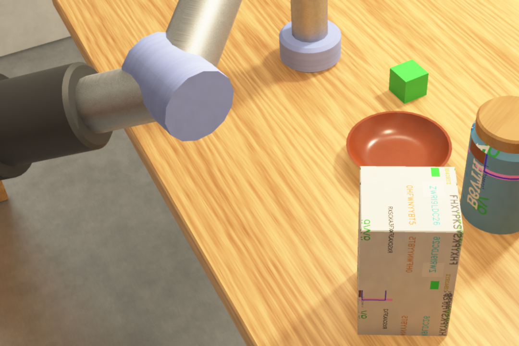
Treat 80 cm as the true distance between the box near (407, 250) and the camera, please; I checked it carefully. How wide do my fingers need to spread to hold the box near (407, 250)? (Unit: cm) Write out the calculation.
Distance from the camera = 80.0 cm (given)
Edge pixels: (357, 250), (460, 251)
Size in the image = √((460 − 357)² + (251 − 250)²) = 103 px
Focal length ≈ 810 px
Actual size = distance from the camera × size in the image ÷ focal length = 80.0 × 103 ÷ 810 = 10.2 cm
